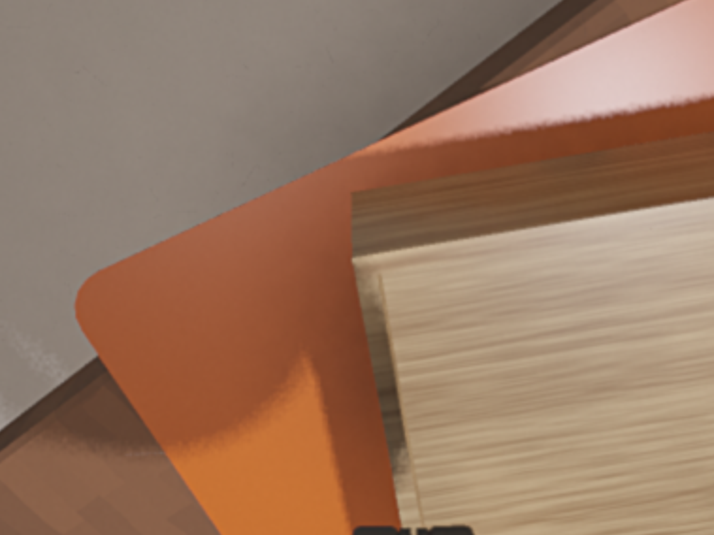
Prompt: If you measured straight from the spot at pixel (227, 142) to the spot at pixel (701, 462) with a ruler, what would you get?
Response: 99.6 centimetres

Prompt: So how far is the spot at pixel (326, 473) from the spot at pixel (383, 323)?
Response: 7.9 centimetres

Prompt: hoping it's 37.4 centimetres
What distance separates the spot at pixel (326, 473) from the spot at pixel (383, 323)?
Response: 7.9 centimetres

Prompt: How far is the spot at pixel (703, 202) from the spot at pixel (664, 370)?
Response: 7 centimetres

